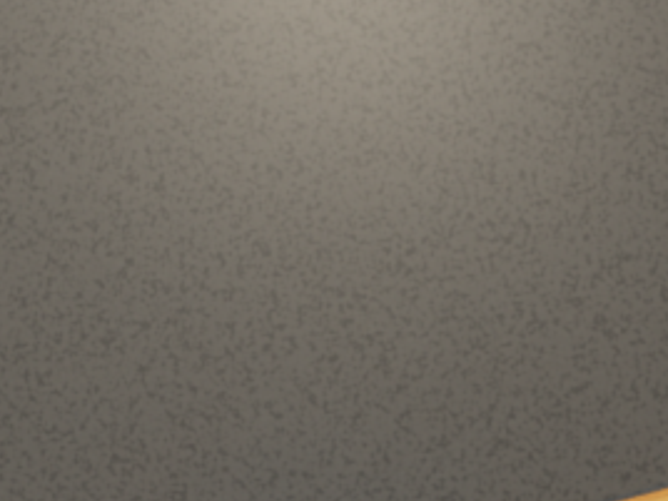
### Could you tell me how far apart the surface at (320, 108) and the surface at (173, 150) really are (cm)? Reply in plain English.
Somewhere around 4.4 cm.

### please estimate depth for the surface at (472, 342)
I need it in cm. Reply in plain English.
26 cm.

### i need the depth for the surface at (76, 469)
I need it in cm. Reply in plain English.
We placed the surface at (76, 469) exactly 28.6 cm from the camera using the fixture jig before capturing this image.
The camera is 28.6 cm from the surface at (76, 469).

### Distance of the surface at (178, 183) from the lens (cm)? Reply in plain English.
The depth is 28 cm.

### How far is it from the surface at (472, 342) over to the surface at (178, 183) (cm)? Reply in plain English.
9.7 cm

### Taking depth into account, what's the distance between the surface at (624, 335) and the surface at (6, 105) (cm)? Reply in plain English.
I get 19.1 cm.

